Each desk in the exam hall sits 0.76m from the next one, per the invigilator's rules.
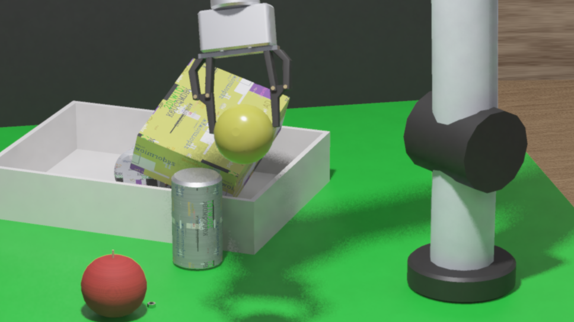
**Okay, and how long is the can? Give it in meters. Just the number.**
0.13

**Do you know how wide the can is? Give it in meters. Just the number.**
0.06

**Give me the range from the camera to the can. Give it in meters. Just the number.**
3.28

